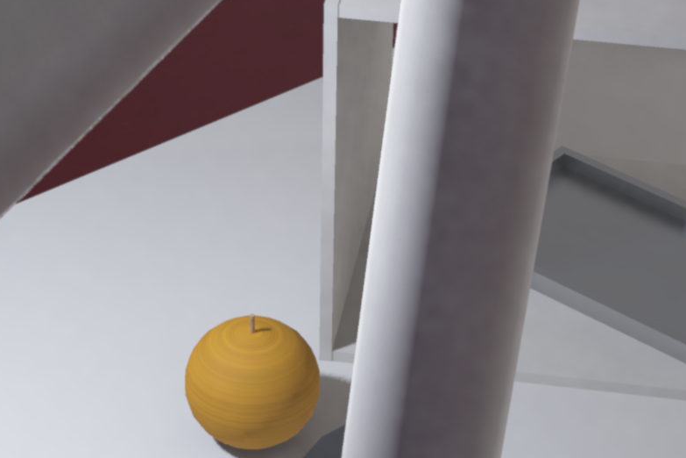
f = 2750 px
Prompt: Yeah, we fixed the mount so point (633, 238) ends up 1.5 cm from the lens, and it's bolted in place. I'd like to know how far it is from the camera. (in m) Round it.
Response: About 1.5 m, going by the photo. Is 1.5 cm a typo?

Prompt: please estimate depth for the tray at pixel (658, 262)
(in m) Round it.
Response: 1.5 m

